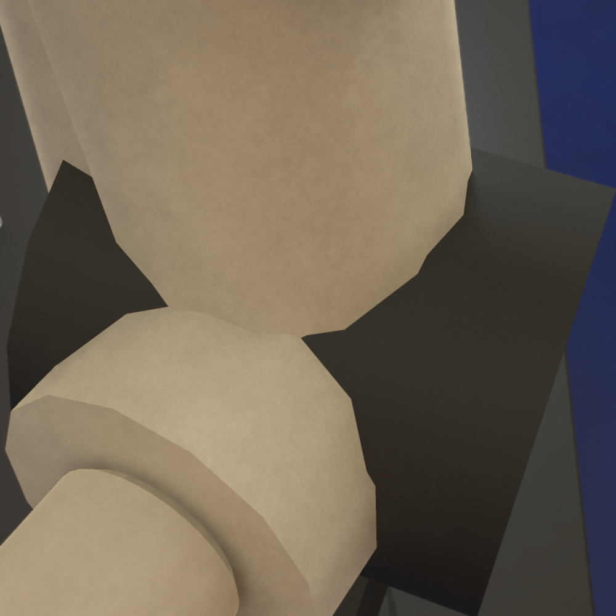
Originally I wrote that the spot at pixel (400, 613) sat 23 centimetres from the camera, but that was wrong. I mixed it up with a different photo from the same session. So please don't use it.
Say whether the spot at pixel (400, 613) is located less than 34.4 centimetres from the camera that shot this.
No.
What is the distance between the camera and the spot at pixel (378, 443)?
About 24.6 centimetres.
